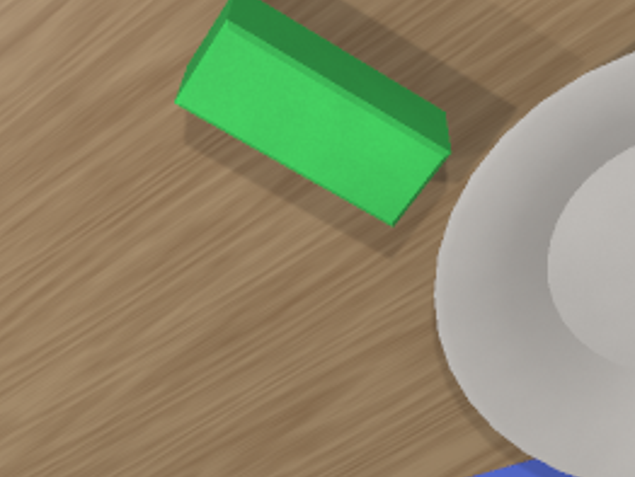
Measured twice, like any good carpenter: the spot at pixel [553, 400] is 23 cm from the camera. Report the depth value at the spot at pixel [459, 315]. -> About 21.6 cm.
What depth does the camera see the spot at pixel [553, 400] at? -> 23 cm.
